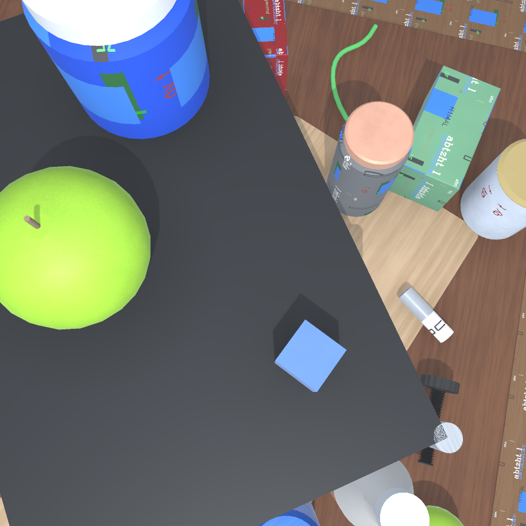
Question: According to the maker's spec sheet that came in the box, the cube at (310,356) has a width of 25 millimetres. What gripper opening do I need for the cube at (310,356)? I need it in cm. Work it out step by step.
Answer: Real size = 2.5 cm (given)
Answer: 2.5 cm
